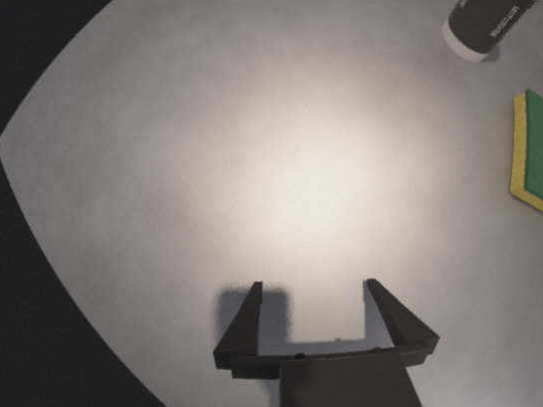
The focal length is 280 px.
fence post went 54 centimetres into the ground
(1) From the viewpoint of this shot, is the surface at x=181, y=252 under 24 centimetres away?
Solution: yes
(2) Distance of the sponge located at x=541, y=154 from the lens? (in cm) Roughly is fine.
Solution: 16 centimetres
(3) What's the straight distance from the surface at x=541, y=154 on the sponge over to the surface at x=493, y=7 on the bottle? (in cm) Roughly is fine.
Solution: 13 centimetres
